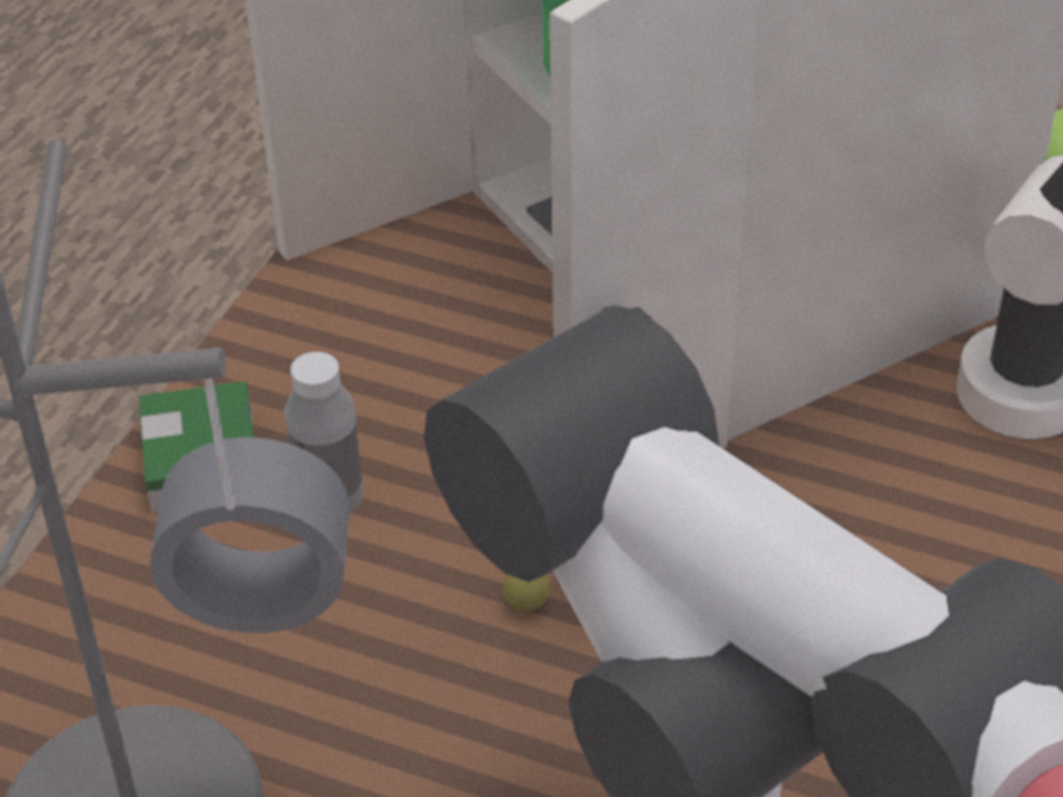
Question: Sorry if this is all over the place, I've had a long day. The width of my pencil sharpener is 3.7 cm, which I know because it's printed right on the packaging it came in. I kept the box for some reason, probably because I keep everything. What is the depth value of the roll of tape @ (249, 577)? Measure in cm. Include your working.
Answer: True size ≈ 9.5 cm
Edges: (156, 524), (345, 546)
Size in pixels = sqrt((345 - 156)^2 + (546 - 524)^2) = 190 px
Focal length ≈ 1990 px
Distance from the camera = focal length * true size / size in pixels = 1990 * 9.5 / 190 = 99.5 cm
